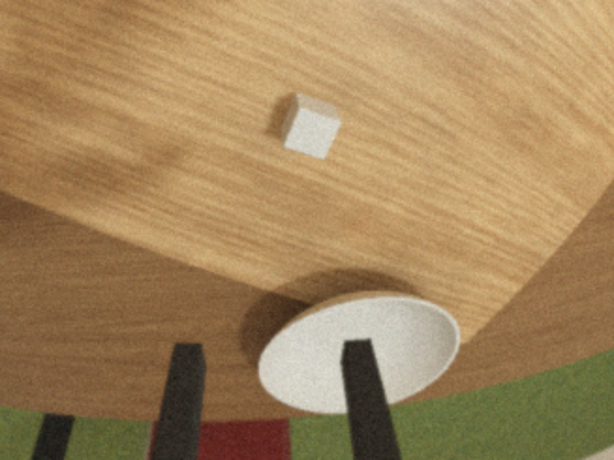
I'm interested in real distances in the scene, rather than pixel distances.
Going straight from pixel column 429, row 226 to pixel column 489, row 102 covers 10.1cm.
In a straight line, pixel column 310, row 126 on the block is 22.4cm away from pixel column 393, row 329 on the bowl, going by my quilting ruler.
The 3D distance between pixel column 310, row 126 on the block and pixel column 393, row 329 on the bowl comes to 22.4cm.
